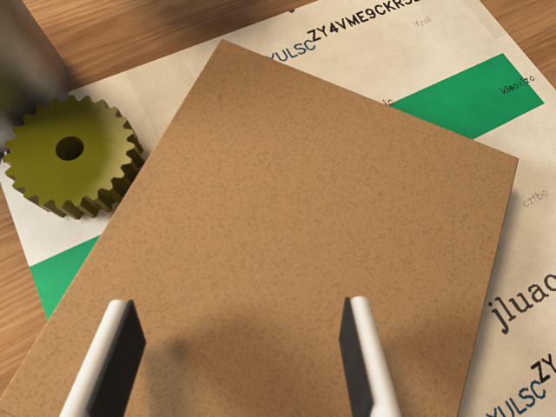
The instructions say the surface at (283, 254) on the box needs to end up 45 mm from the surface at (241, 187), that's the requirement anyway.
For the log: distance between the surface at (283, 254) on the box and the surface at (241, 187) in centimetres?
3.4

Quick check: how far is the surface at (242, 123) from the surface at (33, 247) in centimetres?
10.8

